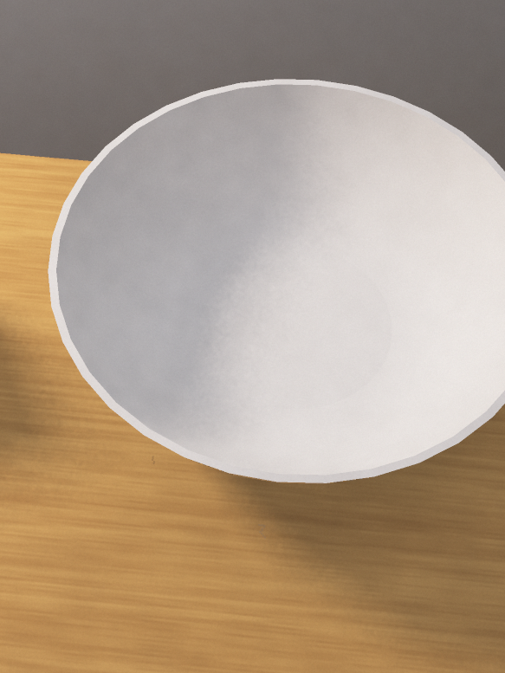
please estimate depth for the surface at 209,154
Around 54 cm

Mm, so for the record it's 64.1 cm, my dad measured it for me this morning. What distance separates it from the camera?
64.1 cm

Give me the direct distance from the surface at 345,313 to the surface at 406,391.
Around 5.2 cm

